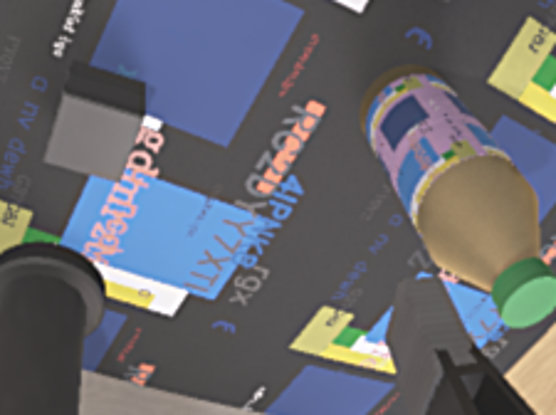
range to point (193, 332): 0.5 metres
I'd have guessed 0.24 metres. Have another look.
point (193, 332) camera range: 0.5 metres
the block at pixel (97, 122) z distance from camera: 0.33 metres
